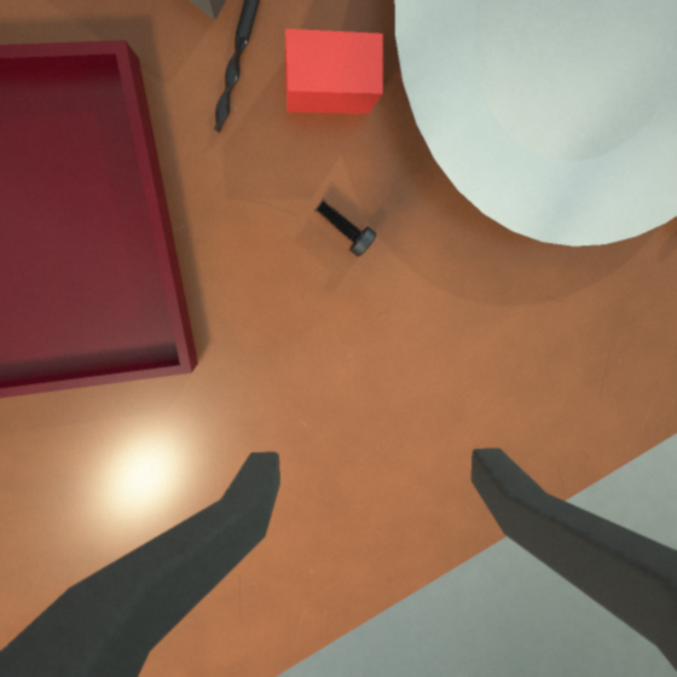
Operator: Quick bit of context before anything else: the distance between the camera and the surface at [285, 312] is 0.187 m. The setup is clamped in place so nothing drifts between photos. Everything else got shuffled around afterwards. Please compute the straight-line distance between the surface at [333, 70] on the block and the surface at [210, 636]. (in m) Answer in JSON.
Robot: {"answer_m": 0.293}
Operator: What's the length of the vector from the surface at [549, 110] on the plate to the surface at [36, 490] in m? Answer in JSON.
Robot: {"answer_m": 0.303}
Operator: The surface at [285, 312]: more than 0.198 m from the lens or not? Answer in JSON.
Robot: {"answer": false}
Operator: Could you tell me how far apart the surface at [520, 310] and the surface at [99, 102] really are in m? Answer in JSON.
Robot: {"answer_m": 0.212}
